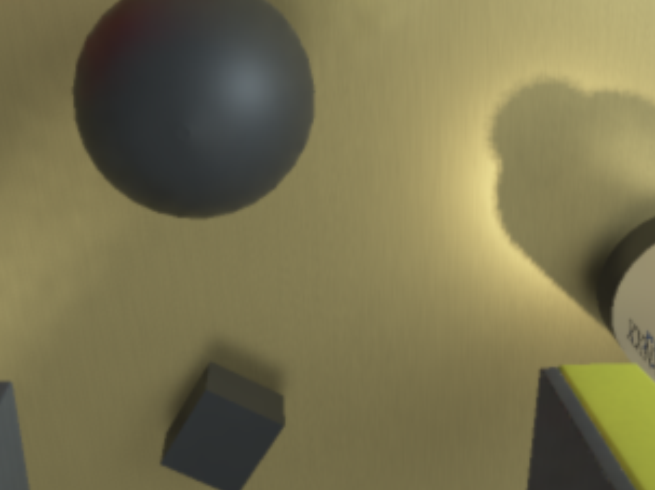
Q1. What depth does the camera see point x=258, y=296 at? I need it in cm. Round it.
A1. 29 centimeters

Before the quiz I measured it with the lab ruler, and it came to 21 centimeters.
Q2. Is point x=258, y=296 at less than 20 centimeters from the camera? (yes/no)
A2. No

